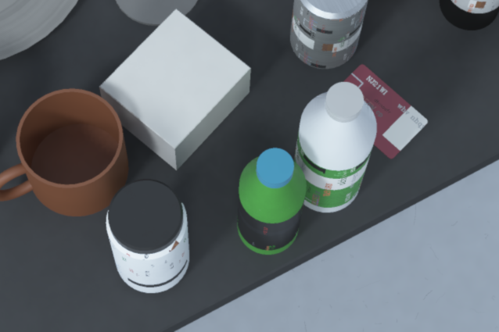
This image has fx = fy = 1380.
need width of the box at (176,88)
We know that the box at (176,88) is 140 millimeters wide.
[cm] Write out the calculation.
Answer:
Actual span = 14.0 cm (given)
Answer: 14.0 cm
